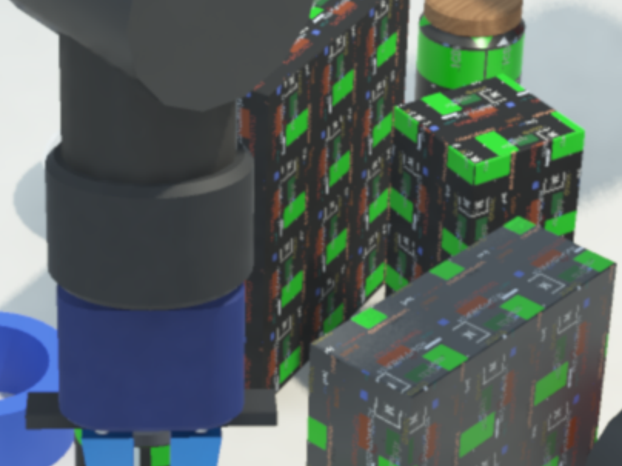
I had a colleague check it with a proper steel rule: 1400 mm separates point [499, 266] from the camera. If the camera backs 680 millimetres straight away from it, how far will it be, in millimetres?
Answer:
2080 millimetres
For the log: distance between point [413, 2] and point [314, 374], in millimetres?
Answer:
Around 920 millimetres
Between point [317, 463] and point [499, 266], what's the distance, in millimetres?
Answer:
Around 153 millimetres
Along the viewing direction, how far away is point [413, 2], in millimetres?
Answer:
Around 2209 millimetres
